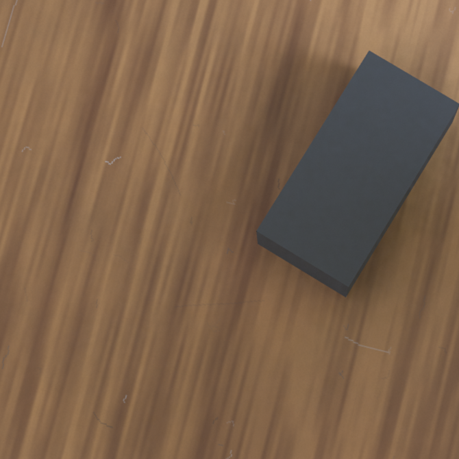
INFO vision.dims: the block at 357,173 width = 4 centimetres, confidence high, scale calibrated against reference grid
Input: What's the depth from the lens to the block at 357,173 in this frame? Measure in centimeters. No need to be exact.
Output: 65
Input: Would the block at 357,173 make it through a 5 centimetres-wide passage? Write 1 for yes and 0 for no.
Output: 1
